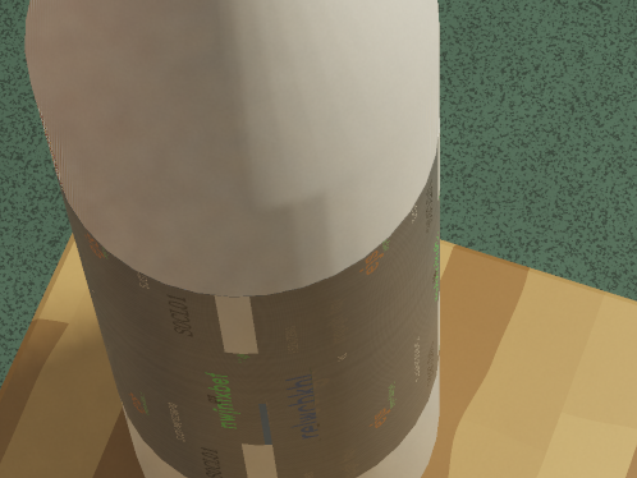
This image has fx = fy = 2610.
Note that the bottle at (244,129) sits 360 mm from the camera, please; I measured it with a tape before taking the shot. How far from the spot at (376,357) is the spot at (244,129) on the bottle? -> 84 mm
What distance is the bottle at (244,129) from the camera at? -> According to the information above, 360 mm.
